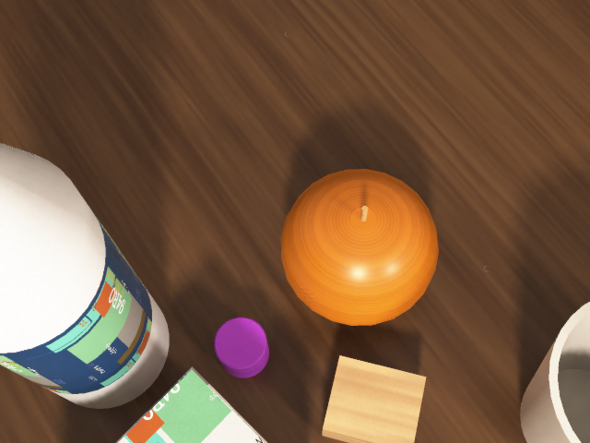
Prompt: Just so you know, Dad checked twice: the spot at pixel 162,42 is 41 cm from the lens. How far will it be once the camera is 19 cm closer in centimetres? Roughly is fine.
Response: 22

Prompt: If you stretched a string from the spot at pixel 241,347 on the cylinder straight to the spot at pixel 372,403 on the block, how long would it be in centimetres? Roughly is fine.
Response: 6

